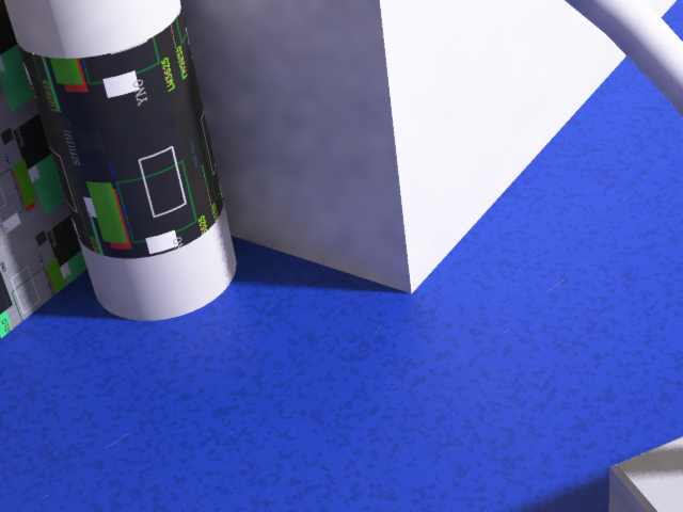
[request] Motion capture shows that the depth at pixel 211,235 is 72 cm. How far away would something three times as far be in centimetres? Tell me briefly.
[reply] Going by the figure you gave, it's 216 cm.
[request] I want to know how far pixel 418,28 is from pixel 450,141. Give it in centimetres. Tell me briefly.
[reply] The direct distance between pixel 418,28 and pixel 450,141 works out to 8.7 cm.
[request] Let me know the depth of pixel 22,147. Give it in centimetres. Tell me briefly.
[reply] The range from the camera to pixel 22,147 is 70.6 cm.
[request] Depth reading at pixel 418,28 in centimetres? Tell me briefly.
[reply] Along the camera's viewing axis, pixel 418,28 is 64.7 cm out.
